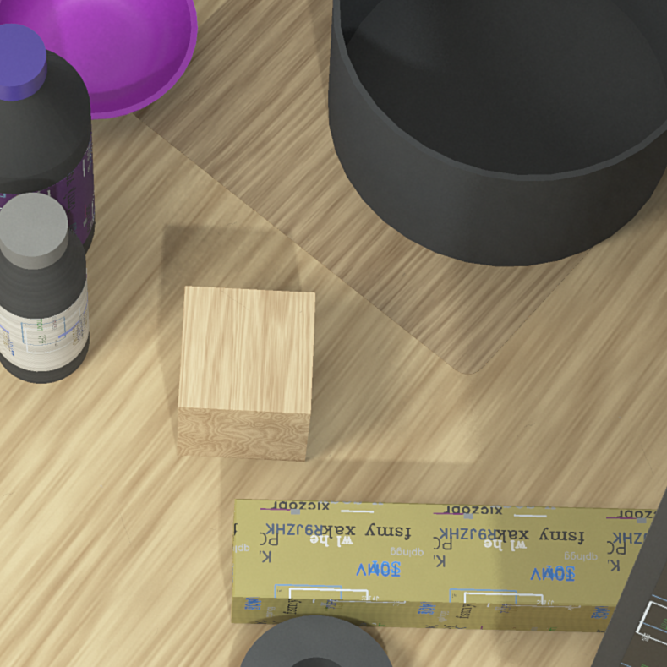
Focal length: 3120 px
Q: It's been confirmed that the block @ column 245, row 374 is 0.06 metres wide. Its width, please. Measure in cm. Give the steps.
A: True size ≈ 6.0 cm (from the question)
No estimate is needed, so the answer is 6.0 cm.
